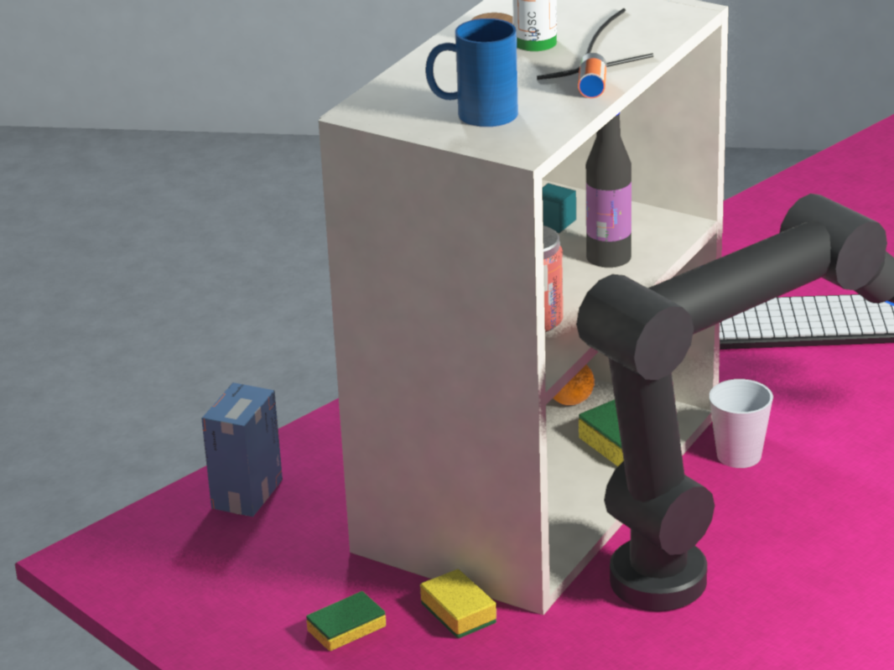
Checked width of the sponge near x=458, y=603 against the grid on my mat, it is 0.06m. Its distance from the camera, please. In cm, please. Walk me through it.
Real span = 6.0 cm, as given
Opposite edges: (441, 621), (475, 585)
Span in pixels = sqrt((475 - 441)^2 + (621 - 585)^2) = 50 px
Focal length: about 2370 px
Depth = focal length * real span / span in pixels = 2370 * 6.0 / 50 = 284.4 cm
